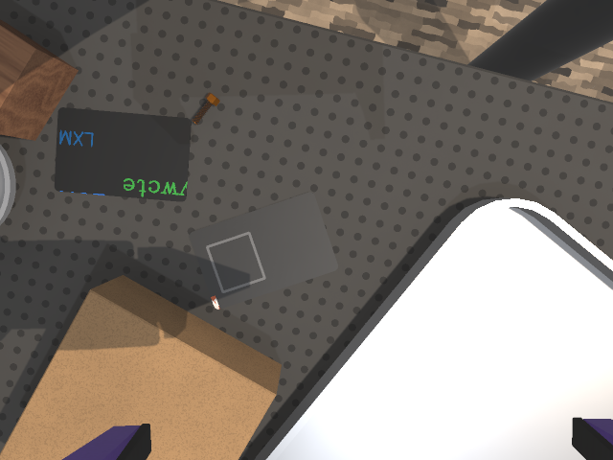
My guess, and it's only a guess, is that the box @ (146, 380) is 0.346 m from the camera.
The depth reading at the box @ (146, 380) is 0.301 m.
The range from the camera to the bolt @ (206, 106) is 0.336 m.
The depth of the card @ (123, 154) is 0.344 m.
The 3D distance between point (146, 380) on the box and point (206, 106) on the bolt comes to 0.169 m.
